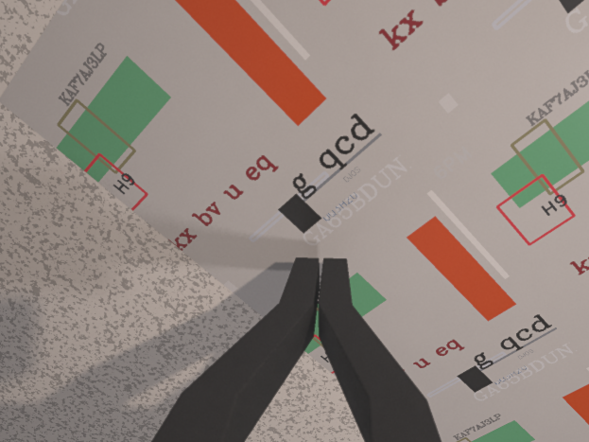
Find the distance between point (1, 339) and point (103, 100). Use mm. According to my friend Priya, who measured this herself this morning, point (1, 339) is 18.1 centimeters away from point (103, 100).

181 mm

